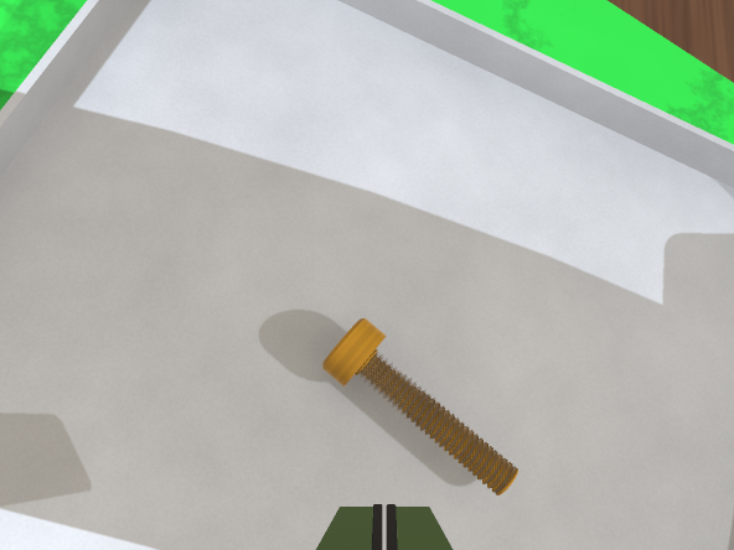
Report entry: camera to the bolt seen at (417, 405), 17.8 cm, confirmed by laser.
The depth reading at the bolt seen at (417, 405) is 17.8 cm.
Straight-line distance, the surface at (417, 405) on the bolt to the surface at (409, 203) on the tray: 6.2 cm.
